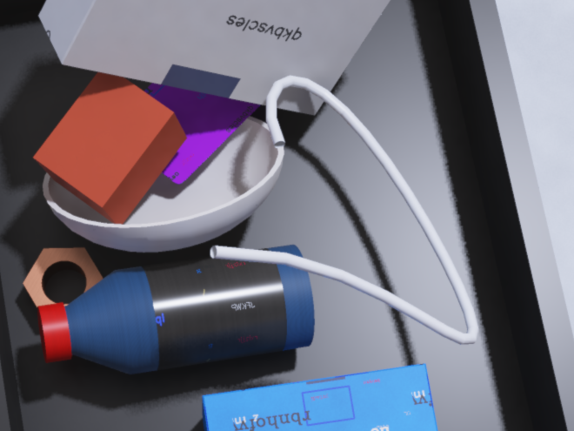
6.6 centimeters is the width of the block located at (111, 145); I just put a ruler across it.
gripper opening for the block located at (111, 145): 6.6 centimeters
